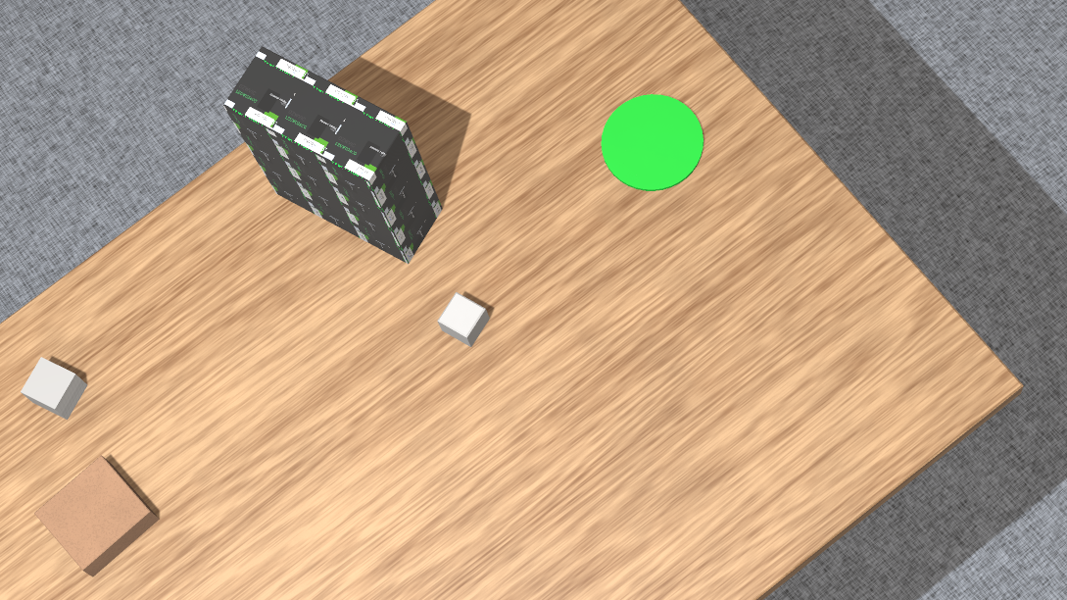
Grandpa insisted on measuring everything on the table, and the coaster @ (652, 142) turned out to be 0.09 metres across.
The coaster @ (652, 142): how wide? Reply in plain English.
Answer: Edge to edge, the coaster @ (652, 142) spans 0.09 metres.
